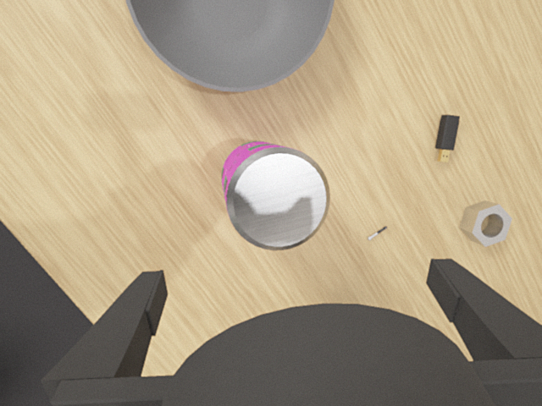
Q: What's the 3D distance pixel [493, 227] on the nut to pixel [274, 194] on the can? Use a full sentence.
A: A string stretched from pixel [493, 227] on the nut to pixel [274, 194] on the can would measure 278 millimetres.
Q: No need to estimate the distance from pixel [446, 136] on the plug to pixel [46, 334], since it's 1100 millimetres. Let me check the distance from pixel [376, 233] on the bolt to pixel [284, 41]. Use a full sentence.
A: The straight-line distance between pixel [376, 233] on the bolt and pixel [284, 41] is 197 millimetres.
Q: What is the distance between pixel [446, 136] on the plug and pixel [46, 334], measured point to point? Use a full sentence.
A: A straight line from pixel [446, 136] on the plug to pixel [46, 334] would be 1100 millimetres long.
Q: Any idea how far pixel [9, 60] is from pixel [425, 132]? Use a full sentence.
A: In the real scene, pixel [9, 60] and pixel [425, 132] are separated by 362 millimetres, point to point.
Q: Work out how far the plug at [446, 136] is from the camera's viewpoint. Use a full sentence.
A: The z-distance from the camera to the plug at [446, 136] is 356 millimetres.
